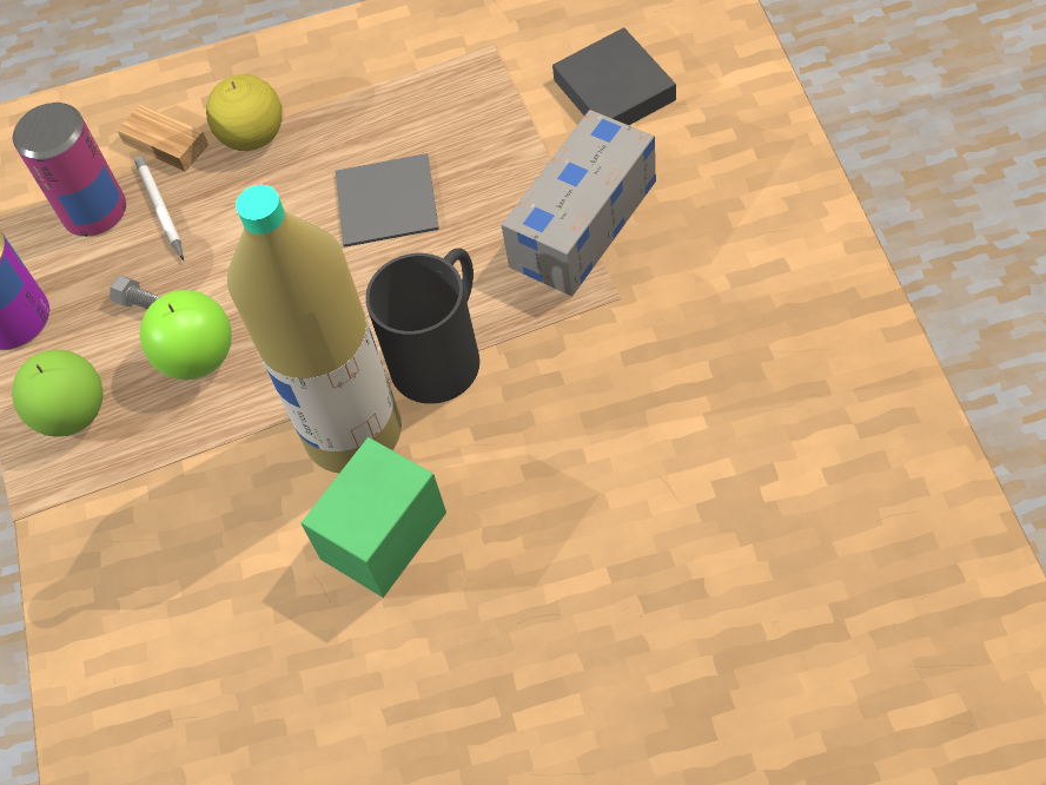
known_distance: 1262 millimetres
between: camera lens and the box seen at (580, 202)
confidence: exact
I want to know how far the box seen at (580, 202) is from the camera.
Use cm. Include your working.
Distance from the camera = 126.2 cm, as given
No estimate is needed, so the answer is 126.2 cm.
